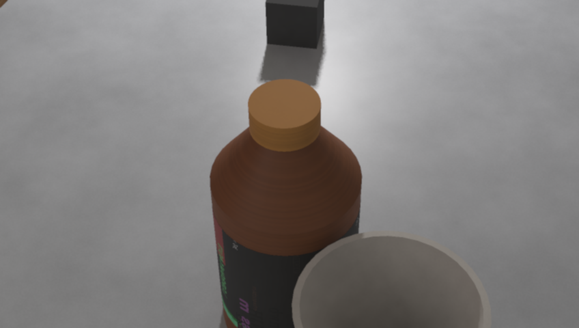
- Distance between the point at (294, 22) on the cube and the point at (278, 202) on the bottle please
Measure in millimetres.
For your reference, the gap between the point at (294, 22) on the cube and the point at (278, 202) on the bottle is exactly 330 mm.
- 330 mm.
